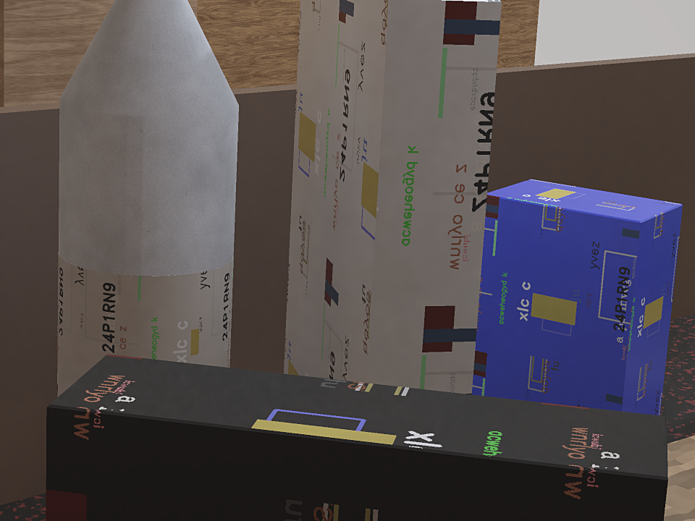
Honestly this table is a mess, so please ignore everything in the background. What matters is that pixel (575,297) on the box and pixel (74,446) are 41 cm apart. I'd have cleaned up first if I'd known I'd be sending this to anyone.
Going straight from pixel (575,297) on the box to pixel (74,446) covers 41 cm.
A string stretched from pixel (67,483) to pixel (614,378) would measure 41.5 cm.
